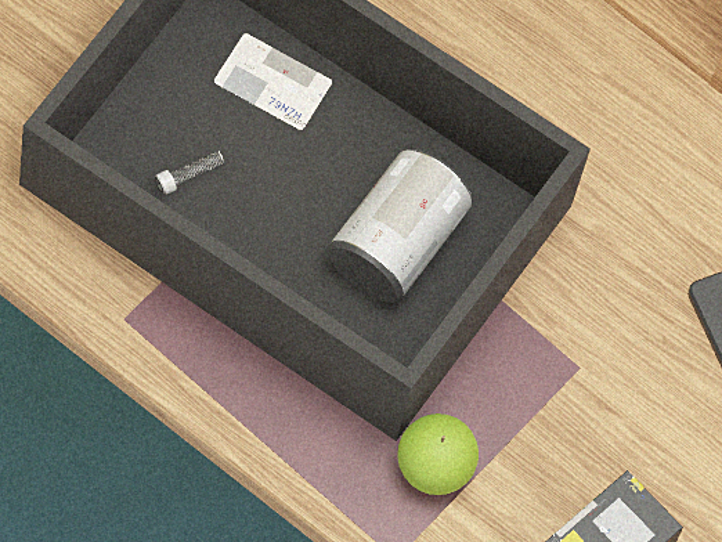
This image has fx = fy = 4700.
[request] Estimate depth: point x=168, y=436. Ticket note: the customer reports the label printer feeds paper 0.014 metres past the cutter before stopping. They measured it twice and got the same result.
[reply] About 4.64 metres
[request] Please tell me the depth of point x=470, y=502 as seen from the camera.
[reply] About 3.82 metres
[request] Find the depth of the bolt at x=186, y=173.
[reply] About 3.89 metres
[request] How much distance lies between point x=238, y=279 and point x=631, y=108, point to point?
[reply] About 0.41 metres
